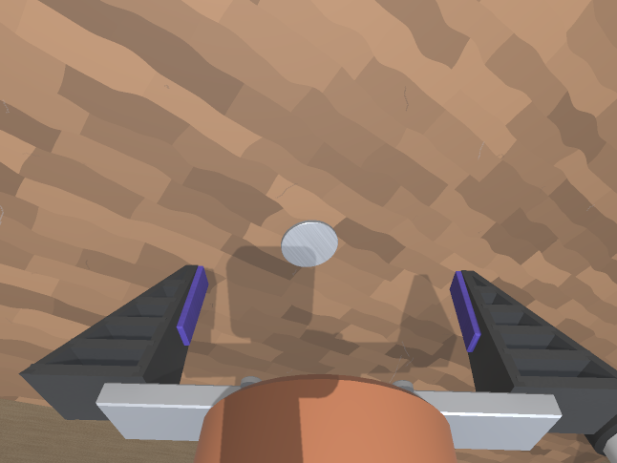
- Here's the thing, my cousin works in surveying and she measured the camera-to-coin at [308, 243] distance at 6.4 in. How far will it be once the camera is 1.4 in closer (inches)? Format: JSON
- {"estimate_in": 5}
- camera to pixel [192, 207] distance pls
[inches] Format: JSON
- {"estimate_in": 5.8}
